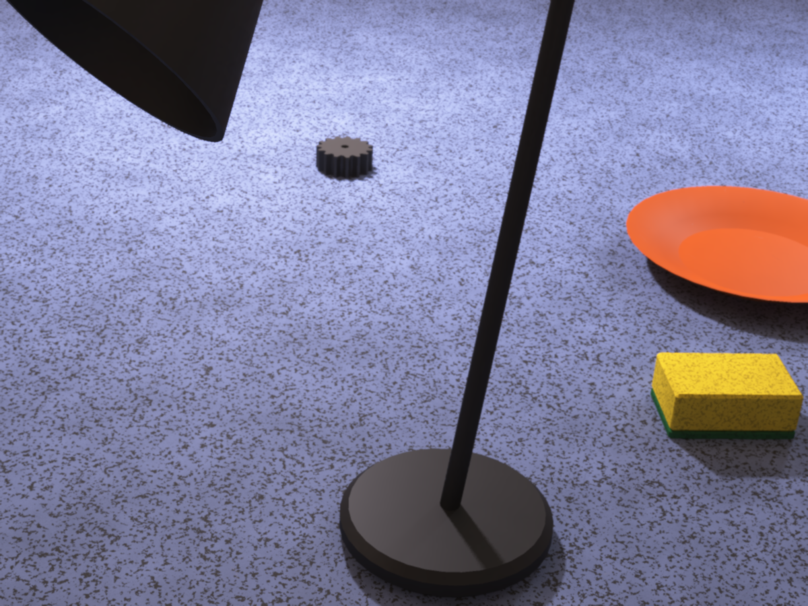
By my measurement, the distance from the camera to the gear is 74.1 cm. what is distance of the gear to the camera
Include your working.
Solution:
Depth ≈ 74.1 cm (from the question)
Answer: 74.1 cm
